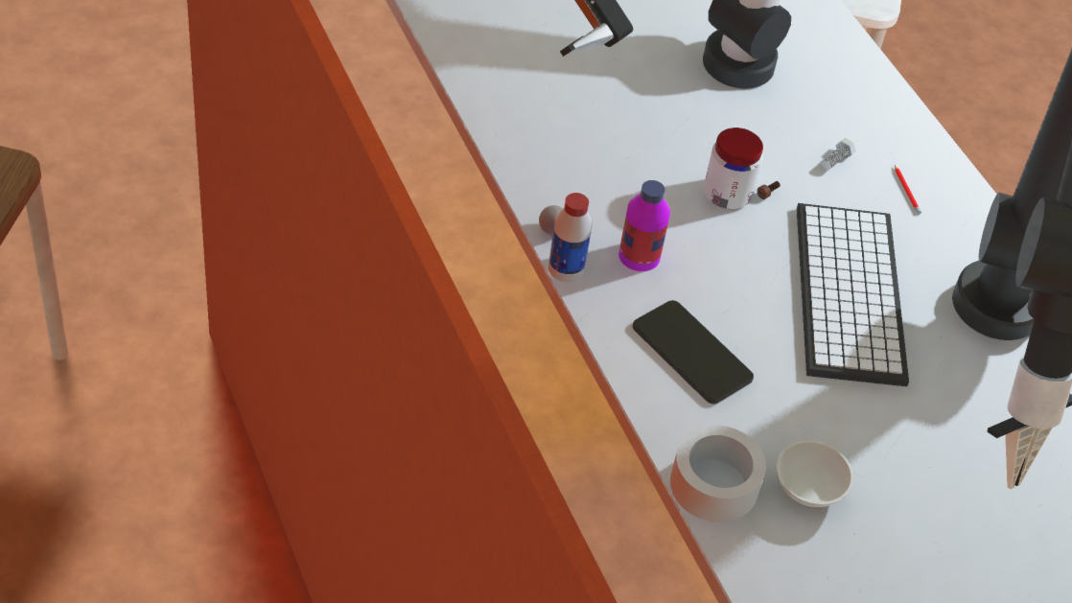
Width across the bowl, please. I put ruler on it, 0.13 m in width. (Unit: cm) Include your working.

True size: about 13.0 cm (as stated)
So the width is 13.0 cm.
